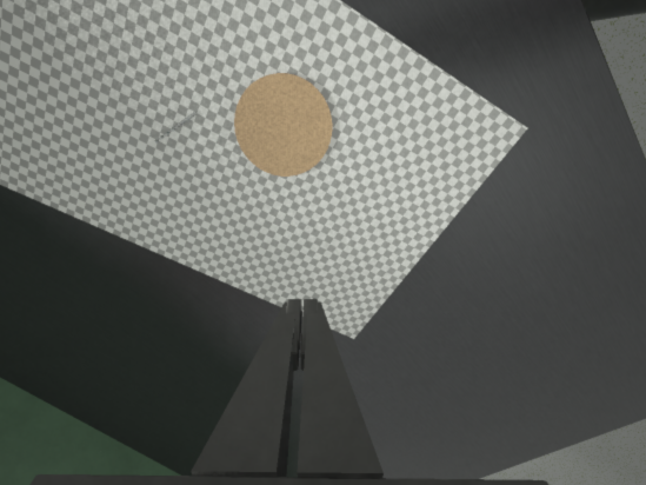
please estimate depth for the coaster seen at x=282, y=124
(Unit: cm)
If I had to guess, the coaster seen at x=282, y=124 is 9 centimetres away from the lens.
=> 34.2 centimeters.
